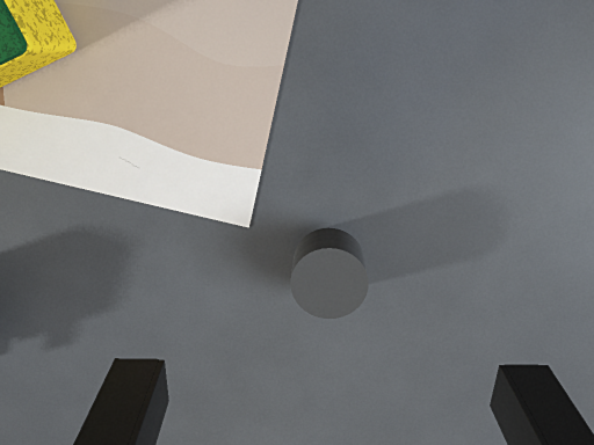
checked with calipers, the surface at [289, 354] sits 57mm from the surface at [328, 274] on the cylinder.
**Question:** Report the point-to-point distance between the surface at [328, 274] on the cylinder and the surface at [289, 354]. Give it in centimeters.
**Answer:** Using the given value, 5.7 cm.

